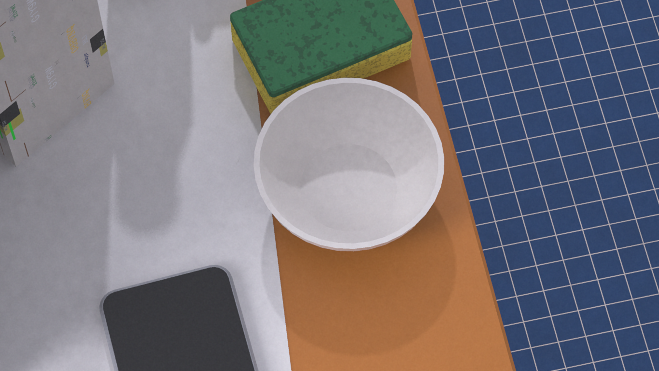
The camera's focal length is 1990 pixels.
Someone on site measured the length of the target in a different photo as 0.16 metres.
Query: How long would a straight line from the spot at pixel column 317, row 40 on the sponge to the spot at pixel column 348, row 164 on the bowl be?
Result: 0.069 metres
